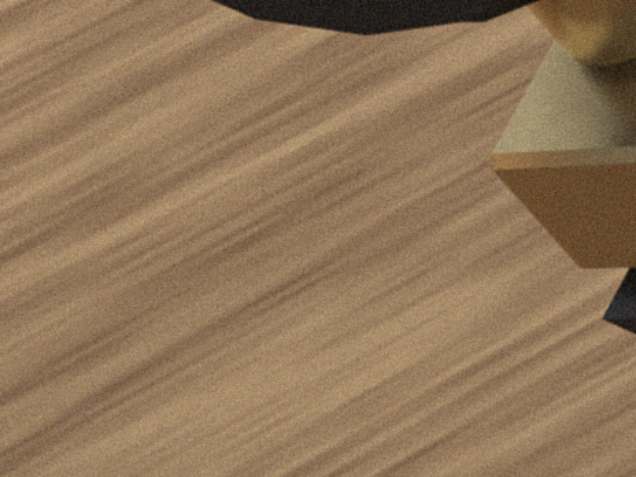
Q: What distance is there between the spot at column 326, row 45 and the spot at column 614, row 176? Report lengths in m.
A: 0.324 m.
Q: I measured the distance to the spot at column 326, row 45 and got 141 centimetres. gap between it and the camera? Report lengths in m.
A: 1.41 m.
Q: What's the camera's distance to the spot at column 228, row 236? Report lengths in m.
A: 1.378 m.
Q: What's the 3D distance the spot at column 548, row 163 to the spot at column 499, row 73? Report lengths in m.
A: 0.279 m.
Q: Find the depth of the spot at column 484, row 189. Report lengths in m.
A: 1.386 m.
